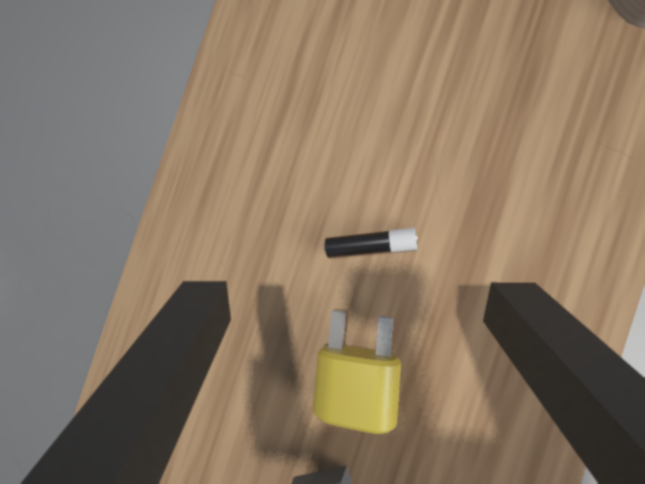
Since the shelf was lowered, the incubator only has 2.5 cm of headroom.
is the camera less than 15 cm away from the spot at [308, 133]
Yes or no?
No

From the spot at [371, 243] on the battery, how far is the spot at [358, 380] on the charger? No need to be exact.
approx 6 cm

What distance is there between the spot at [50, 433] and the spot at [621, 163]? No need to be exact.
approx 34 cm

